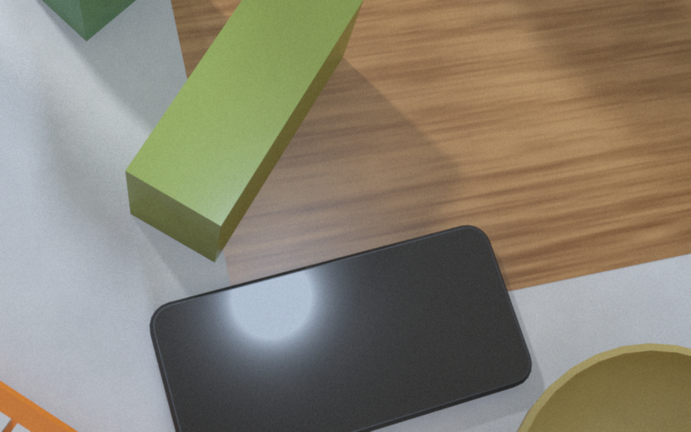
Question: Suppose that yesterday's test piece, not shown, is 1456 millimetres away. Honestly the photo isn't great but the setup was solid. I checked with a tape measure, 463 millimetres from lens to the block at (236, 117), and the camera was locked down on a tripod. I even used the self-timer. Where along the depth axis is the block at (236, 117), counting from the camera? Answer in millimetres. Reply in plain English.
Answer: 463 millimetres, as you mentioned.

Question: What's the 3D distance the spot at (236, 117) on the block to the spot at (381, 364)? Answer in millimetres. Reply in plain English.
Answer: 139 millimetres

